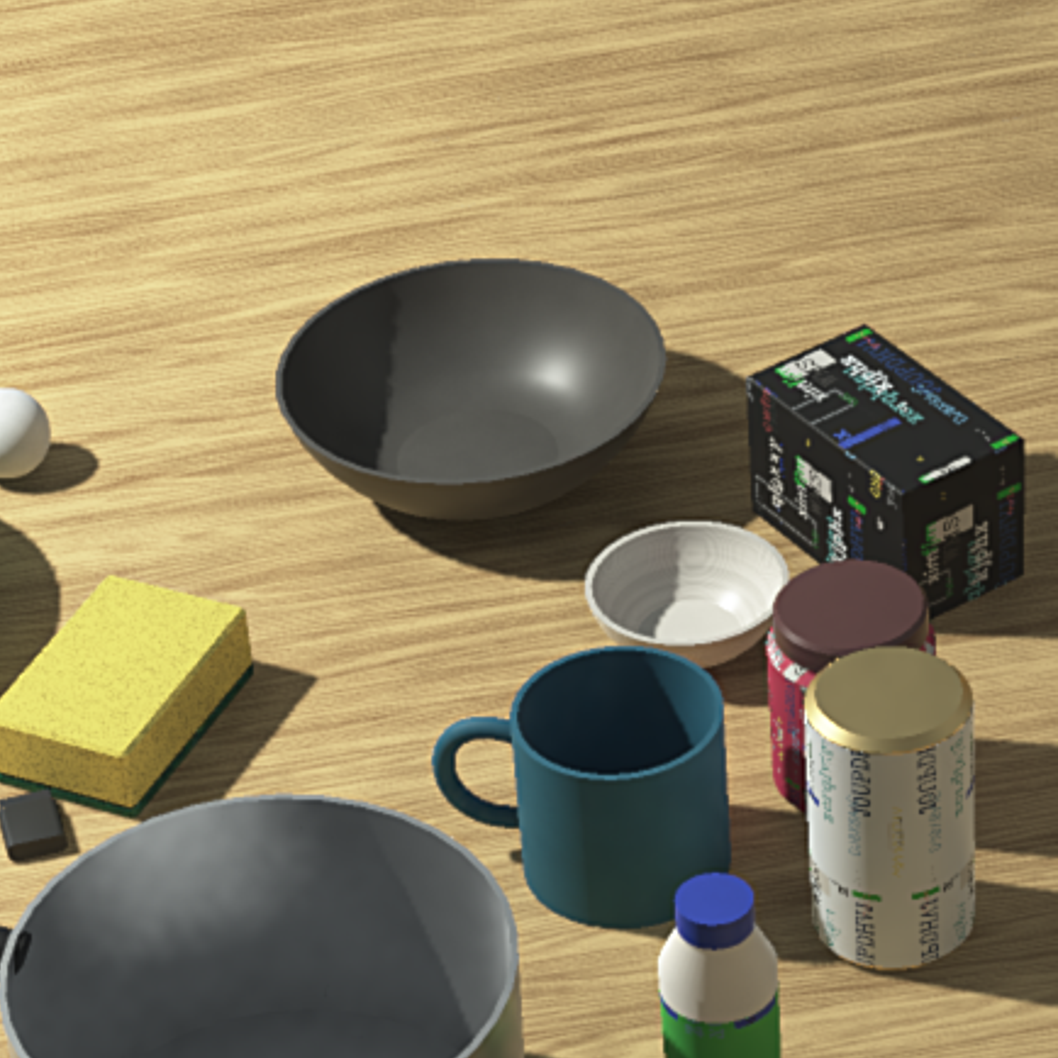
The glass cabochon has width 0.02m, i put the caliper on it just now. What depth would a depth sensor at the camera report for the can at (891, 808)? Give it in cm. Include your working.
Physical span: about 6.4 cm
Edges: (810, 811), (973, 805)
Span in pixels = sqrt((973 - 810)^2 + (811 - 805)^2) = 163 px
Focal length: about 4680 px
Distance from the camera = focal length * physical span / span in pixels = 4680 * 6.4 / 163 = 183.8 cm
